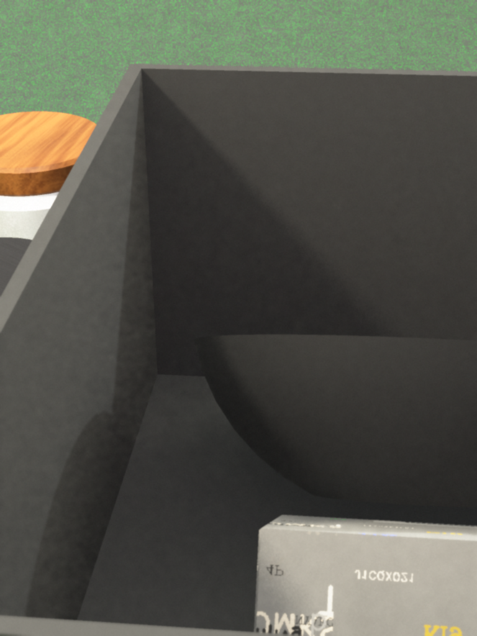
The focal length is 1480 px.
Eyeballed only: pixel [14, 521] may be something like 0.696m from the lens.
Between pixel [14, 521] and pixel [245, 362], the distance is 0.122m.
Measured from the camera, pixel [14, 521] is 0.498m away.
